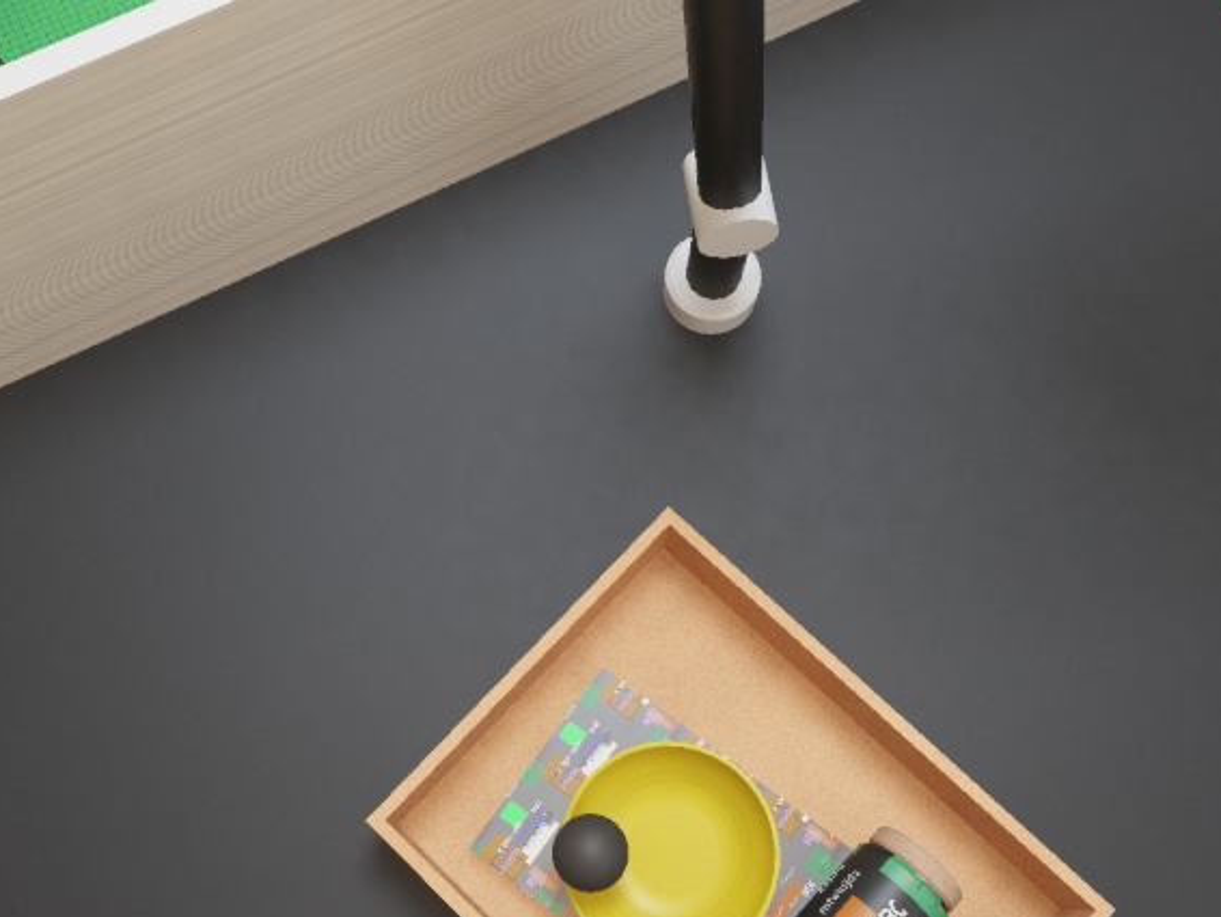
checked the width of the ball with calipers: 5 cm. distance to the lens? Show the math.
Real span = 5.0 cm, as given
Edges: (553, 853), (628, 853)
Span in pixels = 628 - 553 = 75 px
Focal length ≈ 1410 px
Depth = focal length · real span / span in pixels = 1410 · 5.0 / 75 = 94.0 cm
